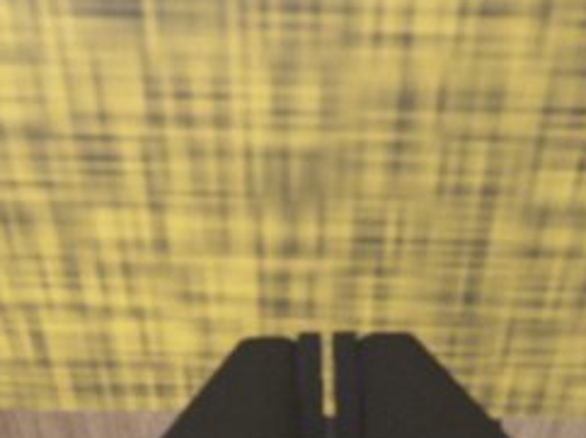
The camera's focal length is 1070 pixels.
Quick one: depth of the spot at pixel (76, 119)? around 248mm
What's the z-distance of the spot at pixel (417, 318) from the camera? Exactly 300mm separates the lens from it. 300mm
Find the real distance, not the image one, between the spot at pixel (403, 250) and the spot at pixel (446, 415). around 188mm
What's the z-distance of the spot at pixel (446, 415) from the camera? around 93mm
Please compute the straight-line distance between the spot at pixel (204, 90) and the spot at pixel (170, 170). around 27mm
